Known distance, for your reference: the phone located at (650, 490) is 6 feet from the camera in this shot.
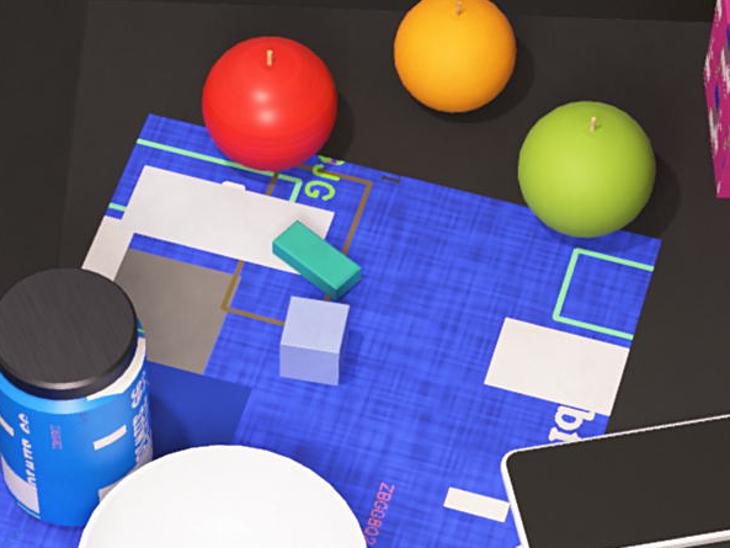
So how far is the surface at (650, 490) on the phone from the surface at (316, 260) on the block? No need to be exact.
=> Straight-line distance, the surface at (650, 490) on the phone to the surface at (316, 260) on the block: 1 foot.
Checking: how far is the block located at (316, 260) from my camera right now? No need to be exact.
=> Along the camera's viewing axis, the block located at (316, 260) is 6 feet out.
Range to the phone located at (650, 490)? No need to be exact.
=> The camera is separated from the phone located at (650, 490) by 6 feet.
